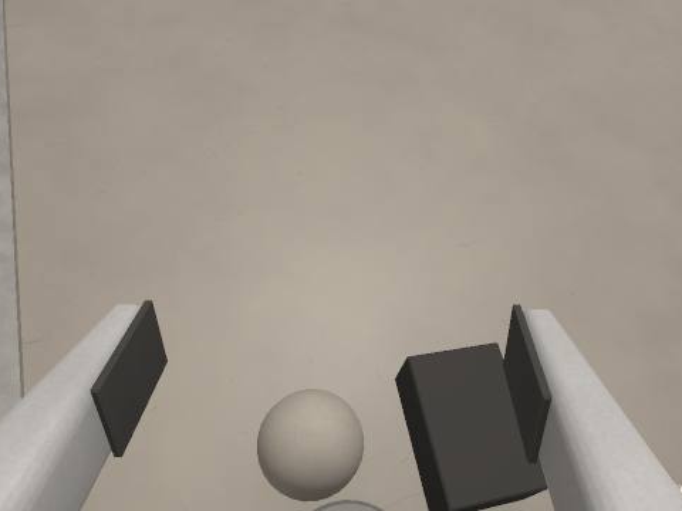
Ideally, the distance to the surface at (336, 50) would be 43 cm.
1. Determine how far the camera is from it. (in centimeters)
39.3 cm
